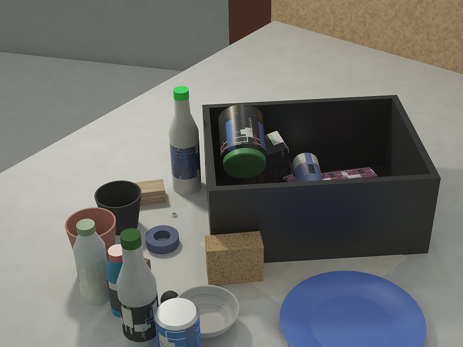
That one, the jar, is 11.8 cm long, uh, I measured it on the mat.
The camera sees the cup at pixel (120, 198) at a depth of 124.6 cm.
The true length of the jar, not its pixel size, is 11.8 cm.
